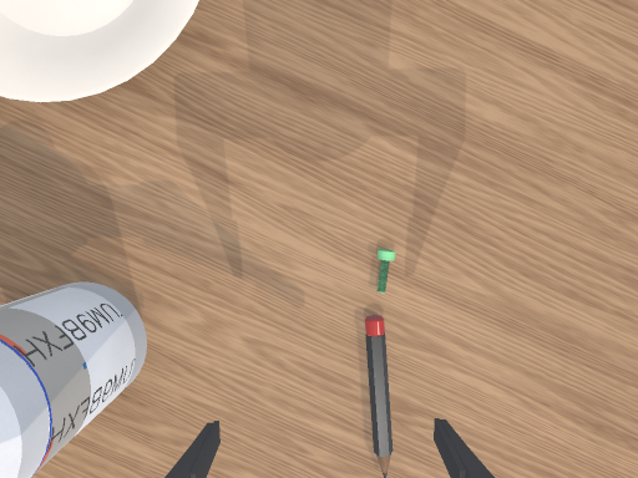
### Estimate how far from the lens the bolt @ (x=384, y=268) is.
It's roughly 227 mm from the lens.

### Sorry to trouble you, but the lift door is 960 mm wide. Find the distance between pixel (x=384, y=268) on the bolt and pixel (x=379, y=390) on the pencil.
Roughly 67 mm.

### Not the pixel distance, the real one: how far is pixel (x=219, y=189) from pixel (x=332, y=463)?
My estimate is 170 mm.

